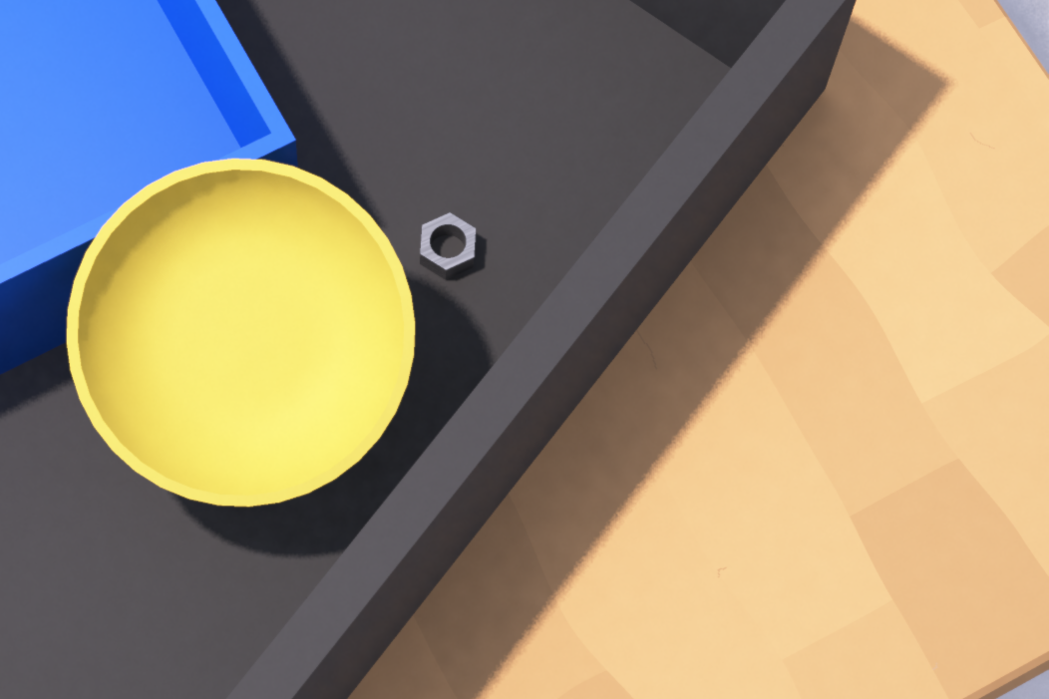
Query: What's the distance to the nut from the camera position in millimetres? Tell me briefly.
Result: Maybe 807 mm.
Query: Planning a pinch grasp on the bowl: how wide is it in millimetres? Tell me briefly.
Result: 95 mm or so.
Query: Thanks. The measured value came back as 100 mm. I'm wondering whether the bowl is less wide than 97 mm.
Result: Nope.
